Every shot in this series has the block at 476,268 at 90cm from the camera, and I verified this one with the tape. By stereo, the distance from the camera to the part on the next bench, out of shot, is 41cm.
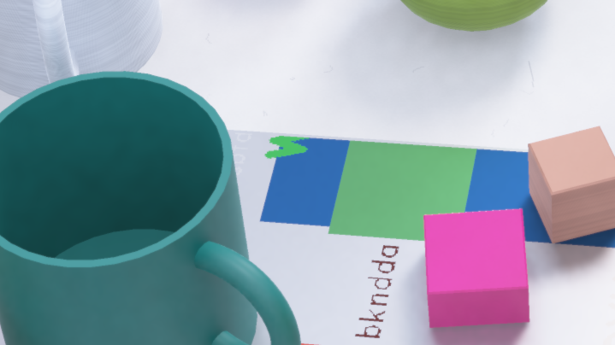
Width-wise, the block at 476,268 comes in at 3cm.
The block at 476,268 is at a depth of 90cm.
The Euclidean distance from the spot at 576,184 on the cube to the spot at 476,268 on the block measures 5cm.
